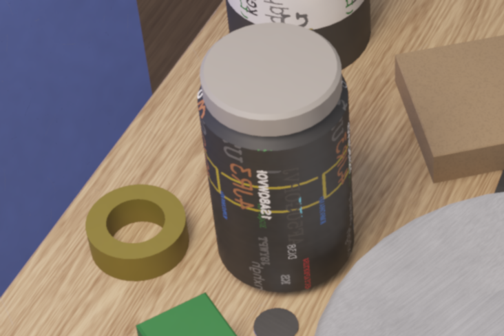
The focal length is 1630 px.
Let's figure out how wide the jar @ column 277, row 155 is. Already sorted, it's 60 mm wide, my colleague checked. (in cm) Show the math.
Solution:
Real size ≈ 6.0 cm (from the question)
There's nothing to calculate: the width is 6.0 cm.
